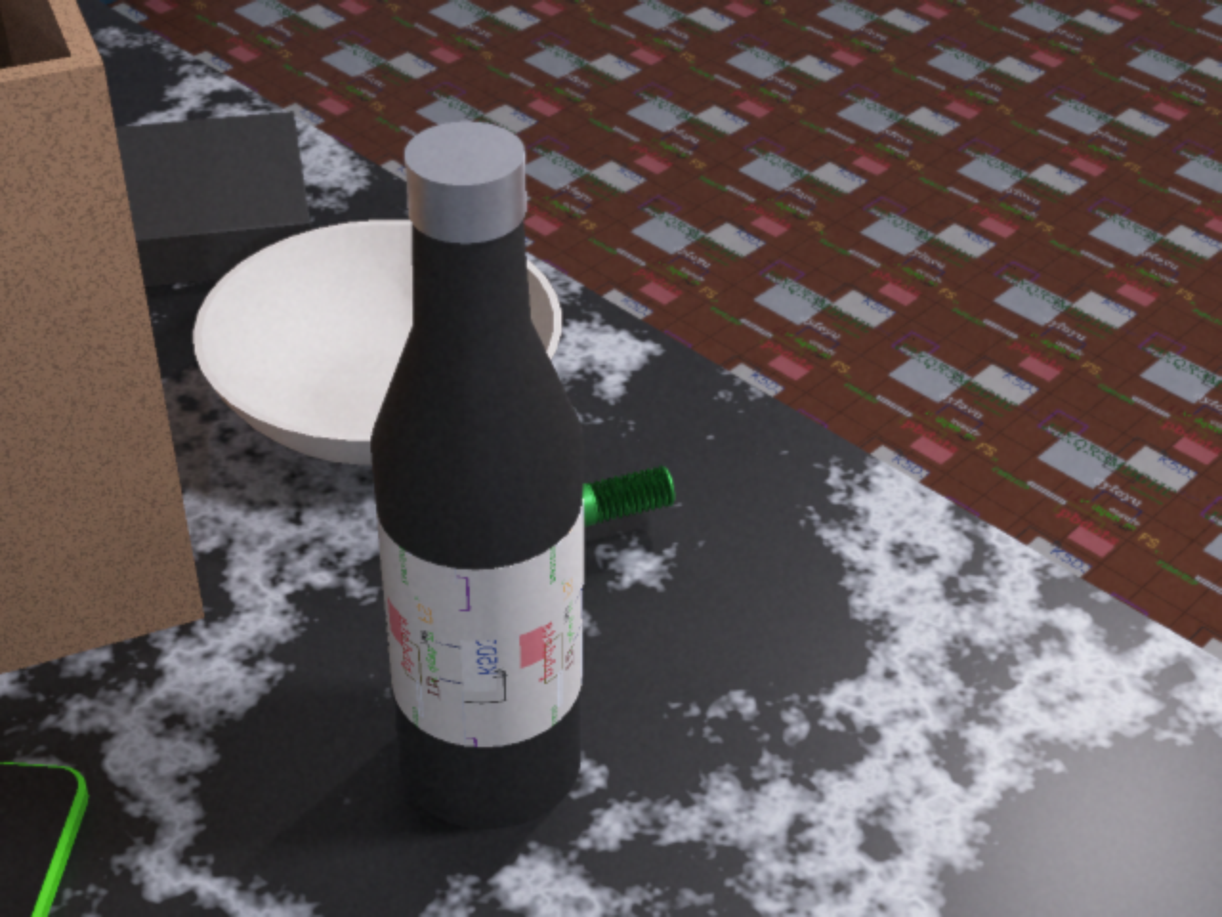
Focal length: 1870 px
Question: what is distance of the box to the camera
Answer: Approximately 32.5 inches

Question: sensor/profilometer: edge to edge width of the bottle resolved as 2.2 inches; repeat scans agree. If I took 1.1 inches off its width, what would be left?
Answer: 1.1 inches

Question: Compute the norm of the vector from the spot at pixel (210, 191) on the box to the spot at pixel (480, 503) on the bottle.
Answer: Approximately 14.4 inches

